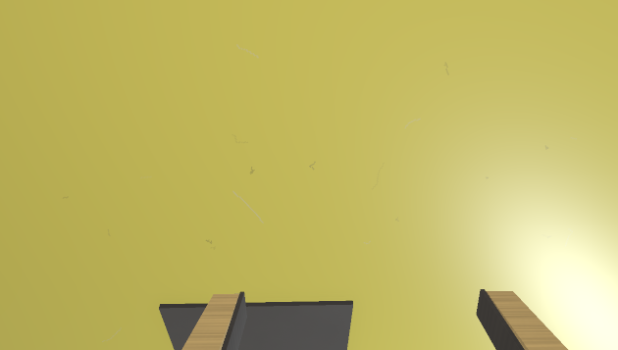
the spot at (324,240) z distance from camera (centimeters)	17.7
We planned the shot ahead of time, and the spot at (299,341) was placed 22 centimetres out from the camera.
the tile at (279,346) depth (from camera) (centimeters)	22.2
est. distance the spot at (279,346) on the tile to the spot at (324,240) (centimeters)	8.9
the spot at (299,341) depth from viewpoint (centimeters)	22
